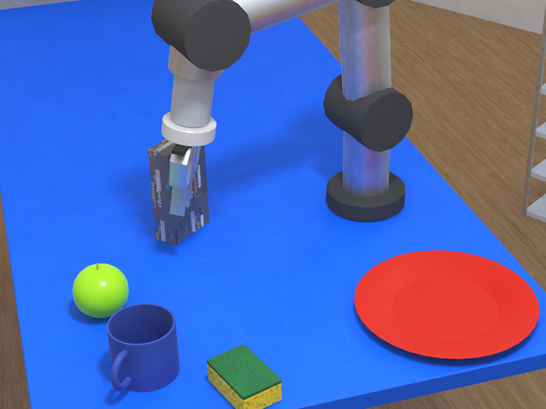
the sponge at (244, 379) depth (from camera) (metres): 1.36
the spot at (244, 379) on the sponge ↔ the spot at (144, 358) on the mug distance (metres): 0.13
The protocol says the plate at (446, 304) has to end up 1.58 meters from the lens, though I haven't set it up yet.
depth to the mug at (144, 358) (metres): 1.36
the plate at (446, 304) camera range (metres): 1.54
